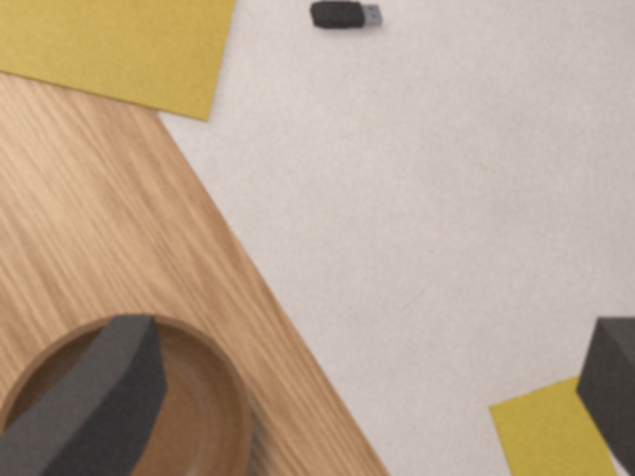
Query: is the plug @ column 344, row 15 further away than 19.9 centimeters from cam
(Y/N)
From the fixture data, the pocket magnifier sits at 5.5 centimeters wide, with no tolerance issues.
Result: Y
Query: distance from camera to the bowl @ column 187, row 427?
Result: About 20.1 centimeters from the camera.
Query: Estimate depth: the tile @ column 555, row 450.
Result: 24.2 centimeters or so.
